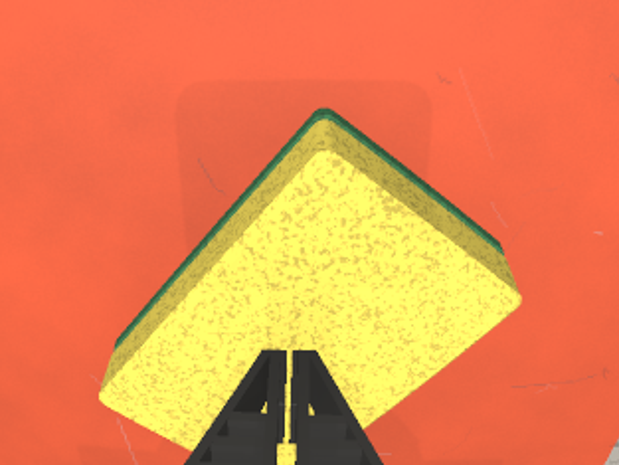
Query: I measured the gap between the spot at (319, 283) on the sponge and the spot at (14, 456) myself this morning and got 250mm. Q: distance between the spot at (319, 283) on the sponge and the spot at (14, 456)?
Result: According to the information above, 250mm.
